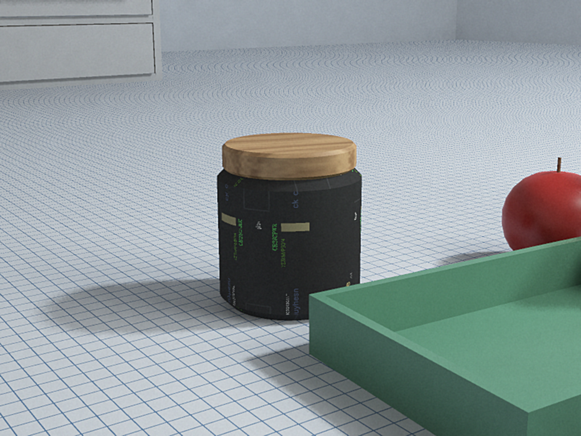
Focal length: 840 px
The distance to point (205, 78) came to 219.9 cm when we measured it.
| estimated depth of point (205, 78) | 219.9 cm |
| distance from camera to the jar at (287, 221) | 51.4 cm |
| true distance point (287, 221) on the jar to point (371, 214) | 30.1 cm |
